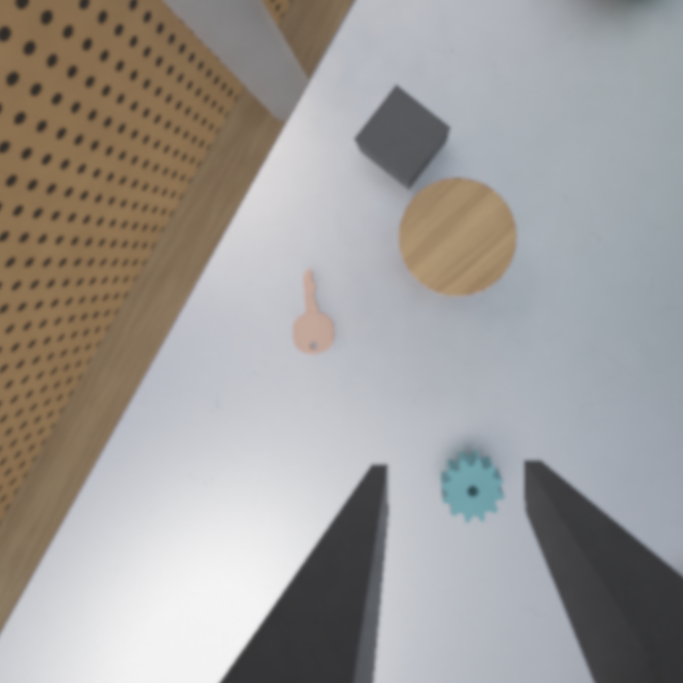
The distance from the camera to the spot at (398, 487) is 28.4 cm.
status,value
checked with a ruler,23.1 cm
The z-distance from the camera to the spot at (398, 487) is 23.1 cm.
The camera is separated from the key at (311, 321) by 22.3 cm.
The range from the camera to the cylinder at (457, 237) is 17.3 cm.
